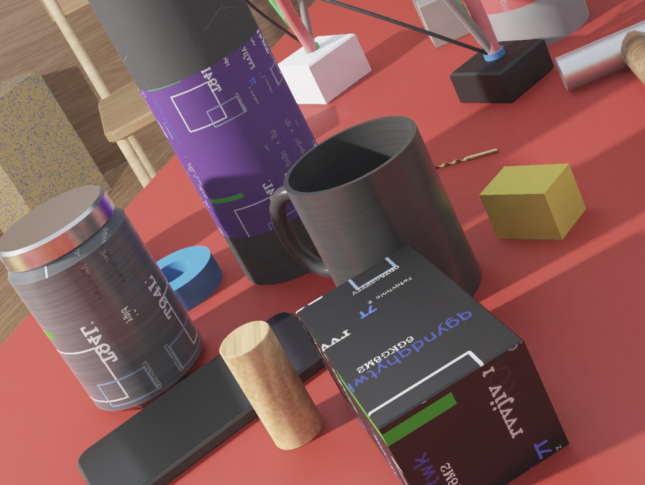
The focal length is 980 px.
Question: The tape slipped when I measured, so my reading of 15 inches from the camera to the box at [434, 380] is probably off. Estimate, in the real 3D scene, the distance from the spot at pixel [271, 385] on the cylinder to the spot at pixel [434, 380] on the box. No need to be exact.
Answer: 4 inches

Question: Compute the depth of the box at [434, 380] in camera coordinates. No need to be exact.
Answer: 16 inches

